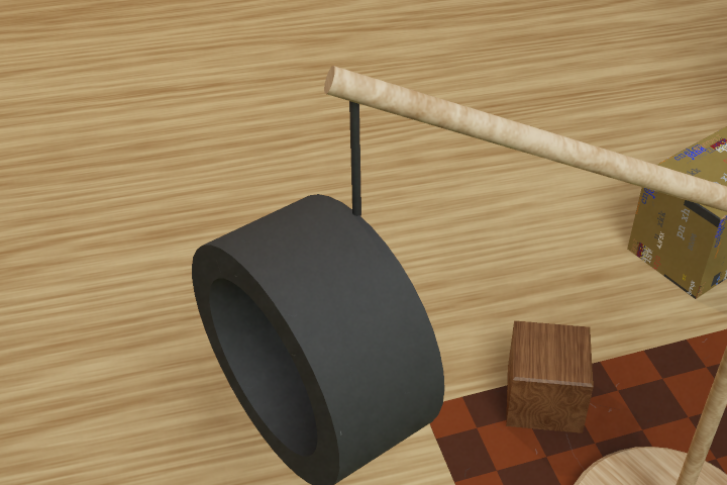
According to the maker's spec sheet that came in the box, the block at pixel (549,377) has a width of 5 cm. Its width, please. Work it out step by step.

Physical size = 5.0 cm (from the question)
Answer: 5.0 cm
